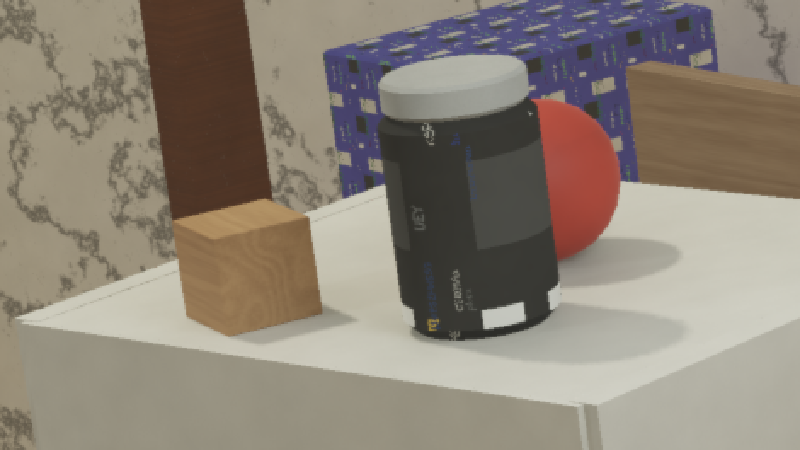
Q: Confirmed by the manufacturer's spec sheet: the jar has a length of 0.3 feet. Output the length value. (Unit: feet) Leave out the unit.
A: 0.3
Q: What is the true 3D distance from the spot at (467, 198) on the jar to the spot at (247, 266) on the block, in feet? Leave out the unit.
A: 0.3
